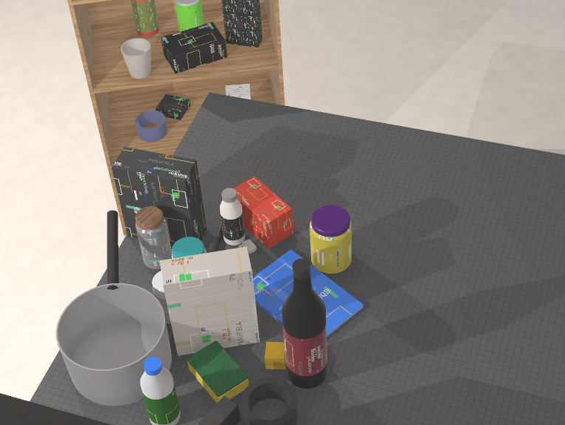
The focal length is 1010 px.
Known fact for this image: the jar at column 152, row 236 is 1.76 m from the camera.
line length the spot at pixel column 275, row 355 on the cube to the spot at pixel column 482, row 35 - 2.02 m.
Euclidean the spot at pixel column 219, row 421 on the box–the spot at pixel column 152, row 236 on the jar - 0.37 m.
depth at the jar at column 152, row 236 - 1.76 m.
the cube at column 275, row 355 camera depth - 1.64 m.
